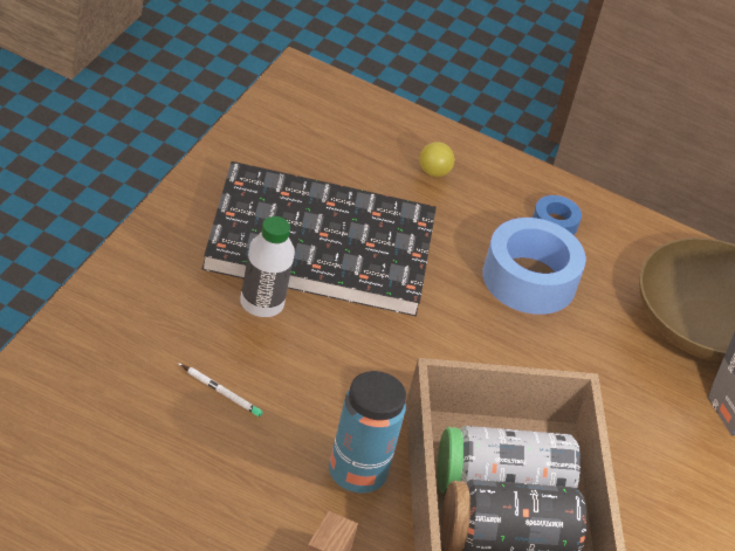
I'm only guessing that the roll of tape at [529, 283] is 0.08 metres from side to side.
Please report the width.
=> Around 0.11 metres.
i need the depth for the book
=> Around 2.4 metres.
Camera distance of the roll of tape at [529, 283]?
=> Around 2.38 metres.
